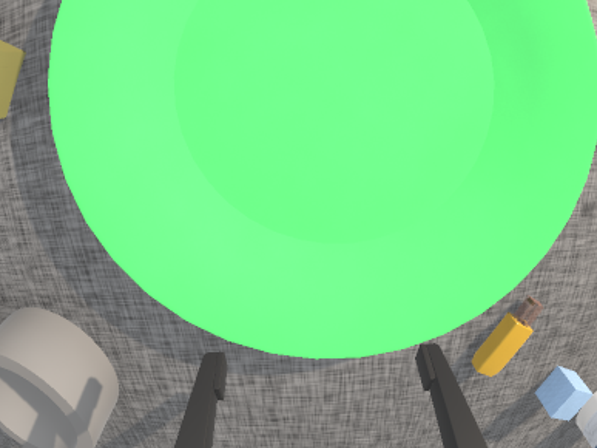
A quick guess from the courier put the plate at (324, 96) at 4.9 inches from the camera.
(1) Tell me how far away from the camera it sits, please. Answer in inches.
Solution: 5.9
